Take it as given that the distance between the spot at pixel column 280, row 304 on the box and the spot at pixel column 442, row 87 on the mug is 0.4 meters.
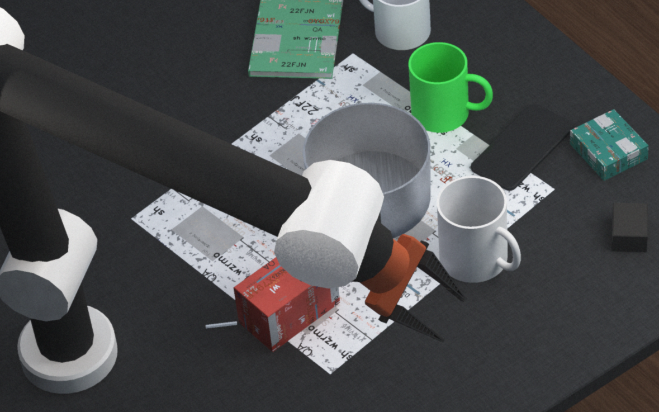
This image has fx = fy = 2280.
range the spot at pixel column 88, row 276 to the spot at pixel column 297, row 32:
0.5 meters
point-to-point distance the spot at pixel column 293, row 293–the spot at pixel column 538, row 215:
0.4 meters
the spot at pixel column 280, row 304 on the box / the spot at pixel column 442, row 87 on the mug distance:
0.4 meters
